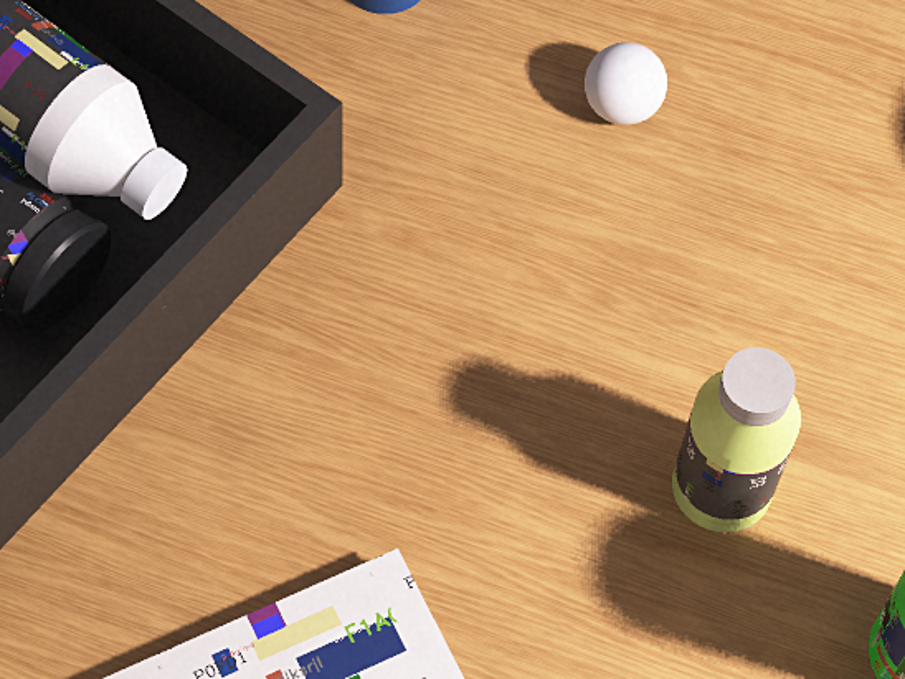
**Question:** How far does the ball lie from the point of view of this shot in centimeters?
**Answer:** 114.5 centimeters

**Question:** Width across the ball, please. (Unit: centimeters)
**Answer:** 3.9 centimeters

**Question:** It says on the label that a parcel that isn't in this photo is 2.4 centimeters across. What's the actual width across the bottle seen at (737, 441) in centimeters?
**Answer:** 4.3 centimeters

